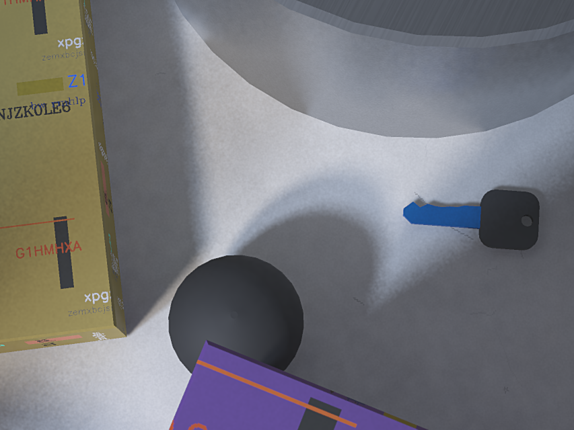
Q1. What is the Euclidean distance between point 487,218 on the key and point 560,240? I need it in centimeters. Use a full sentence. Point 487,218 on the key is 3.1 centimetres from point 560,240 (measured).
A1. Measured in 3D, the distance from point 487,218 on the key to point 560,240 is 3.1 centimetres.

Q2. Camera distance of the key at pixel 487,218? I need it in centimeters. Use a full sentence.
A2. Relative to the camera, the key at pixel 487,218 sits at a depth of 58.3 centimetres.

